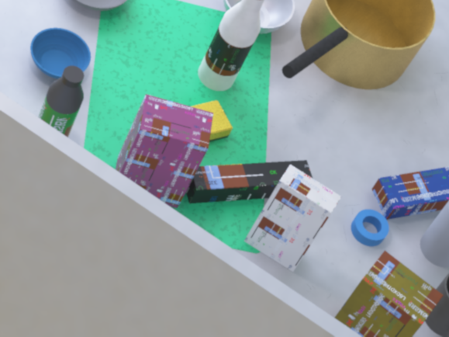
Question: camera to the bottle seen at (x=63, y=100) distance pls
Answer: 2.4 meters

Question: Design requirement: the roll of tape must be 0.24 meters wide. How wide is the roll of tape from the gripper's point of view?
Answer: 0.06 meters

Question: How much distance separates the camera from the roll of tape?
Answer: 2.61 meters

